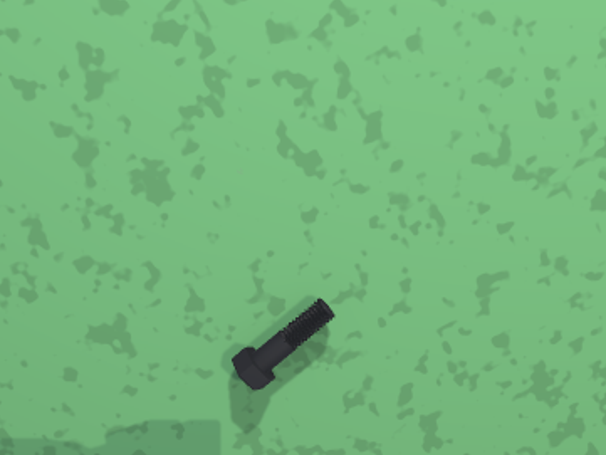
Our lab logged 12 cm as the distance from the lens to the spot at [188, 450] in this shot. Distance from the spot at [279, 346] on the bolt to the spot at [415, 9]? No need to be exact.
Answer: 6 cm.
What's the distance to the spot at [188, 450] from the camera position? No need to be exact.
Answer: 12 cm.
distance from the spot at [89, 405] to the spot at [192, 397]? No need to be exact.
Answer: 2 cm.
